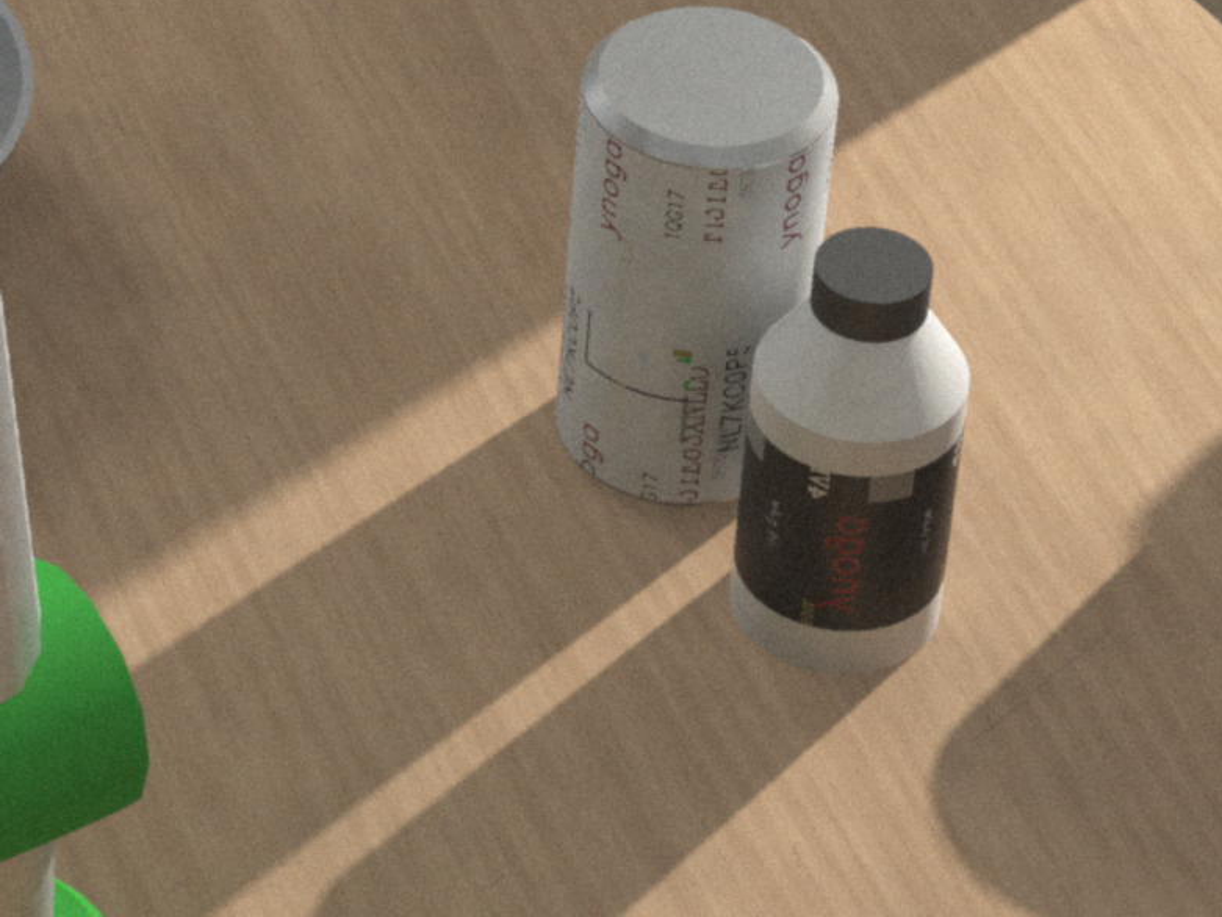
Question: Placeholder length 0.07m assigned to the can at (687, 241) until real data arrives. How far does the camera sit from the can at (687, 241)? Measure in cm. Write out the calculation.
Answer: Real size ≈ 13.3 cm
Edge pixels: (664, 504), (718, 8)
Size in pixels = √((718 − 664)² + (504 − 8)²) = 499 px
Focal length ≈ 6460 px
Depth = focal length × real size / size in pixels = 6460 × 13.3 / 499 = 172.2 cm
